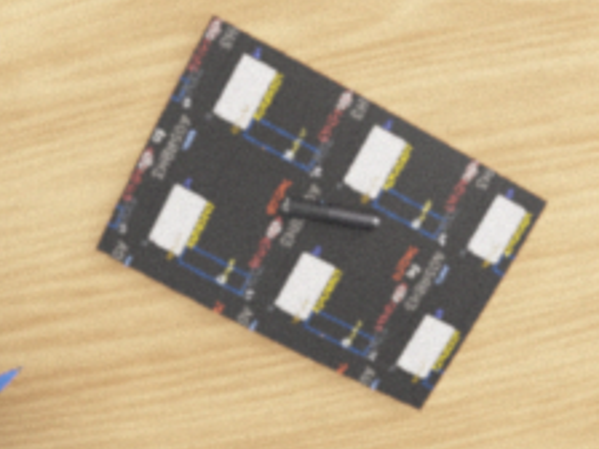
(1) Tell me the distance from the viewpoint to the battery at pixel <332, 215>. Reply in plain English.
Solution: The distance from the camera to the battery at pixel <332, 215> is 357mm.
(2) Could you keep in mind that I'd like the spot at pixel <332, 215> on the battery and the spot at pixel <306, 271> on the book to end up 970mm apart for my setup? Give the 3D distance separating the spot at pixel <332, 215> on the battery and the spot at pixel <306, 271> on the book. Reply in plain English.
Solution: In the real scene, the spot at pixel <332, 215> on the battery and the spot at pixel <306, 271> on the book are separated by 36mm, point to point.
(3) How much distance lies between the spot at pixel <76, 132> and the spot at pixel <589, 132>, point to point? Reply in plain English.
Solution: The straight-line distance between the spot at pixel <76, 132> and the spot at pixel <589, 132> is 273mm.
